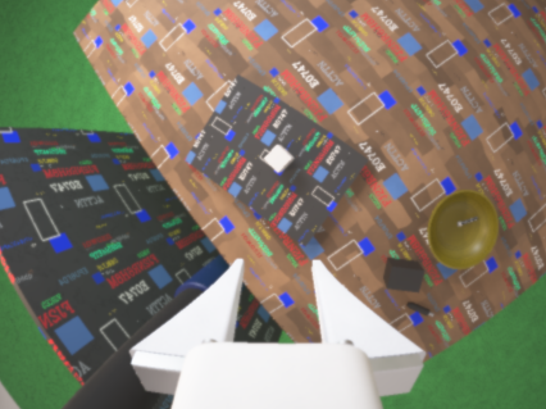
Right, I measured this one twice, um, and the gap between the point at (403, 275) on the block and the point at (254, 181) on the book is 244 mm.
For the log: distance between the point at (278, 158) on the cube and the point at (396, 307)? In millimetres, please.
287 mm
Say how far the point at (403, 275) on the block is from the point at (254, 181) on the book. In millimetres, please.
244 mm
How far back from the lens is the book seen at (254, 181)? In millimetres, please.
424 mm
